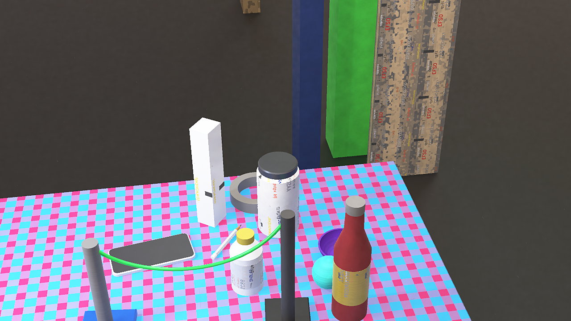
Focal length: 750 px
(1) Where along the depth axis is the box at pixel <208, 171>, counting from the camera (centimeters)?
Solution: 137.5 cm
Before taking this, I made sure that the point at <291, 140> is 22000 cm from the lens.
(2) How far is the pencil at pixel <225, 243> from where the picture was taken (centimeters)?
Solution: 139.8 cm
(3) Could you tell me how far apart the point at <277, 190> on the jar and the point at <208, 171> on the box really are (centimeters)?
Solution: 13.3 cm
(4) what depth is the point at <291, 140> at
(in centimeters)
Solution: Roughly 324.5 cm. The 22000 cm figure must have the wrong number or unit.
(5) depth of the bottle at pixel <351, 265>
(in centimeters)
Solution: 117 cm
